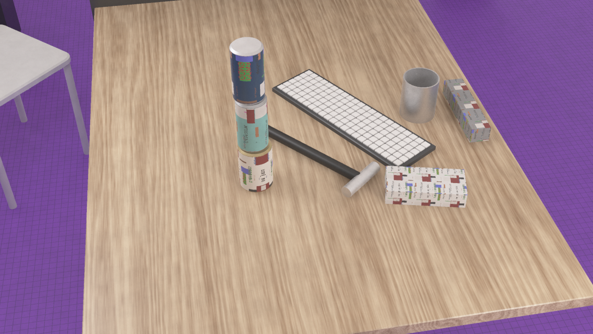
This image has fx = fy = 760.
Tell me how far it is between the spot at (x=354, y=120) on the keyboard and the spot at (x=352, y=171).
0.2 m

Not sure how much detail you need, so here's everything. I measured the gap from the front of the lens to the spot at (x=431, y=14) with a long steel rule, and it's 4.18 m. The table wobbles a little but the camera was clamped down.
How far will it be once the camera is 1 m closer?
3.18 m

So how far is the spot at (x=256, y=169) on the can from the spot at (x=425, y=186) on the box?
0.39 m

